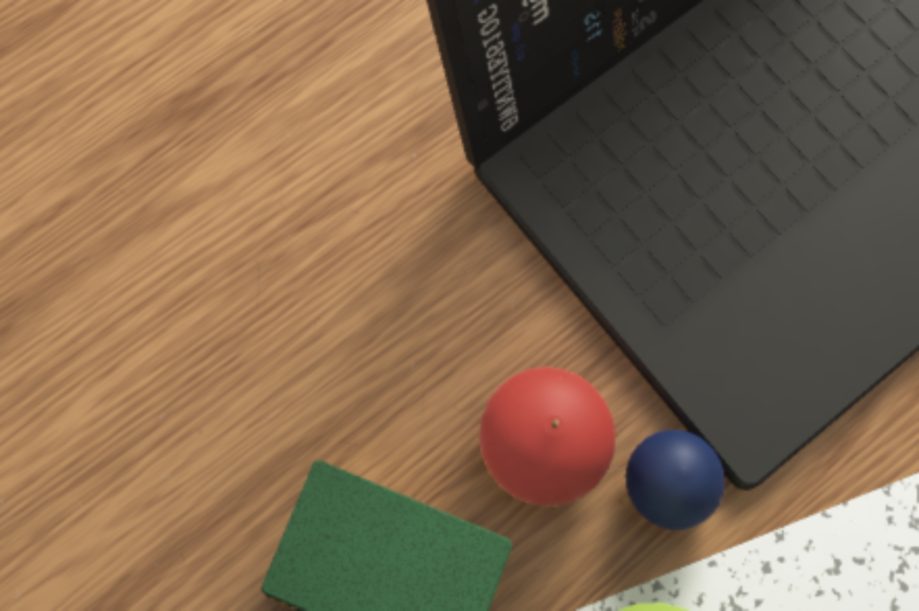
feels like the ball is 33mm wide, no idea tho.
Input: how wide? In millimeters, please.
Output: about 42mm
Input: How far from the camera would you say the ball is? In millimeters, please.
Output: about 666mm
